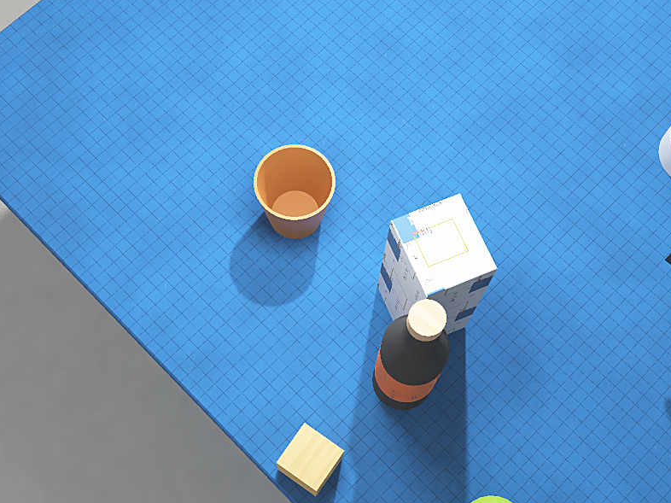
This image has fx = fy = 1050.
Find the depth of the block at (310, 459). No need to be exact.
0.97m
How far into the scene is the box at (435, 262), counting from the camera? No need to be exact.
0.89m
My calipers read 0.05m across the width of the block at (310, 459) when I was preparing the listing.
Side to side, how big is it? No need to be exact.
0.05m
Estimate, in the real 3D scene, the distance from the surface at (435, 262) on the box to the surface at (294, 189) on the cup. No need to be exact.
0.28m
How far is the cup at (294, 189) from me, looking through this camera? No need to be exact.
1.18m
